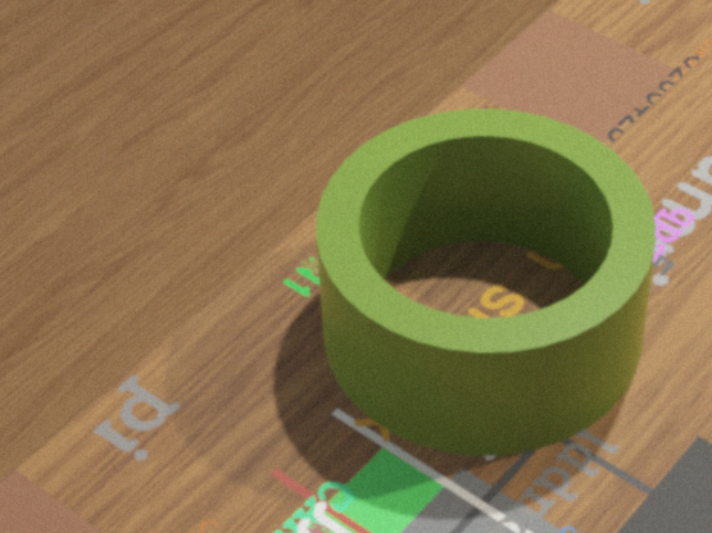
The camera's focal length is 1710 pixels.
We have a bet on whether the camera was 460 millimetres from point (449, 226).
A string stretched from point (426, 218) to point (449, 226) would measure 11 millimetres.
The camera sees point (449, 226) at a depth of 565 millimetres.
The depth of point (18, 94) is 1953 millimetres.
